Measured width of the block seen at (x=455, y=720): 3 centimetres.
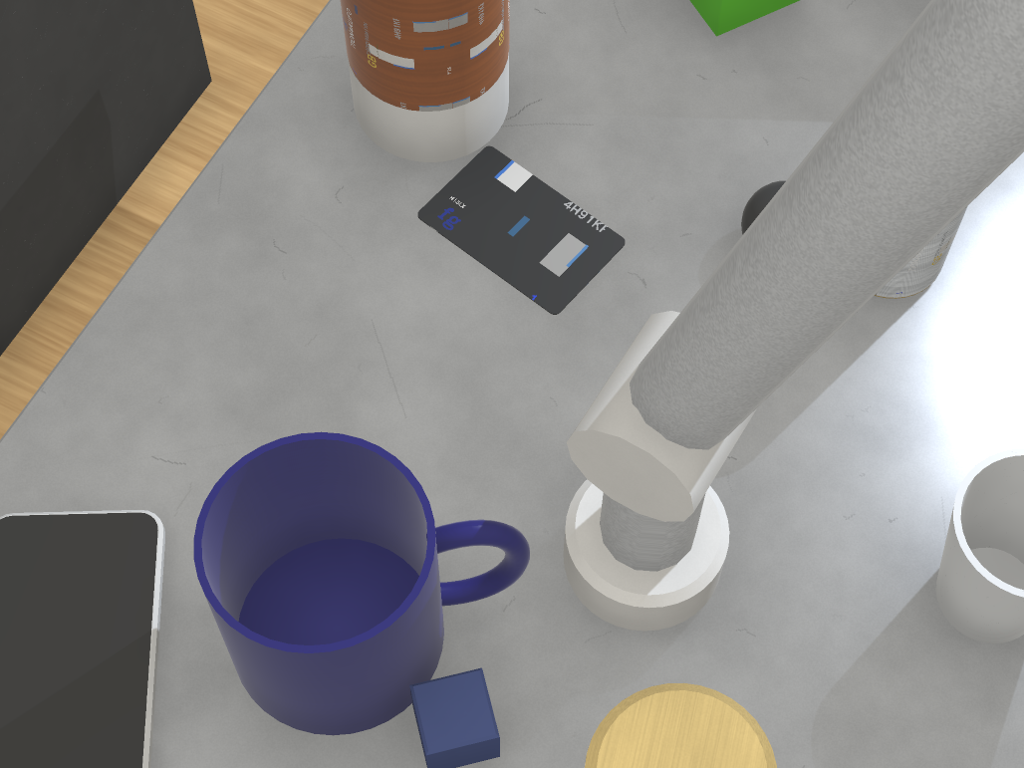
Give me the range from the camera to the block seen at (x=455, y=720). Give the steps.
Actual size = 3.0 cm (given)
Endpoints: (418, 730), (492, 711)
Size in pixels = √((492 − 418)² + (730 − 711)²) = 76 px
Focal length ≈ 1760 px
Depth = focal length × actual size / size in pixels = 1760 × 3.0 / 76 = 69.5 cm
